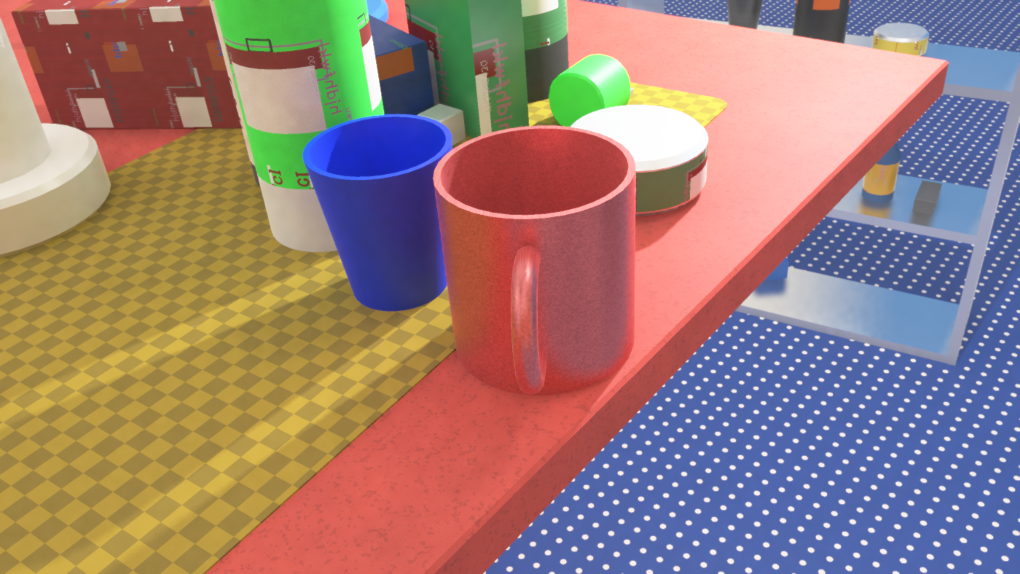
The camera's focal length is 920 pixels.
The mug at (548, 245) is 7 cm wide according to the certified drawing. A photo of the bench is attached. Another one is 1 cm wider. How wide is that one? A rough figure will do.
8 cm

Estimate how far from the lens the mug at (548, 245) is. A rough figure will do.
About 31 cm

